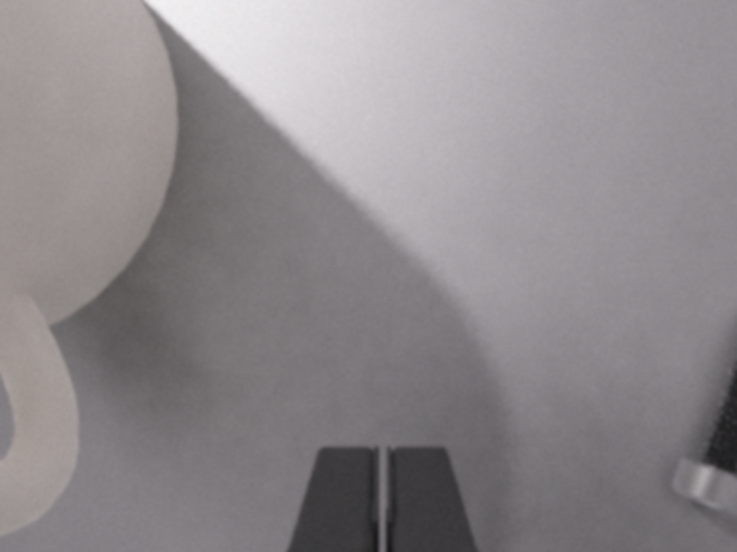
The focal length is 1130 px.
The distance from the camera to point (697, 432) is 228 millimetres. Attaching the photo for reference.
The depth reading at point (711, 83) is 233 millimetres.
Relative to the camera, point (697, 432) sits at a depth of 228 millimetres.
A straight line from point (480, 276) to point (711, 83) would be 62 millimetres long.
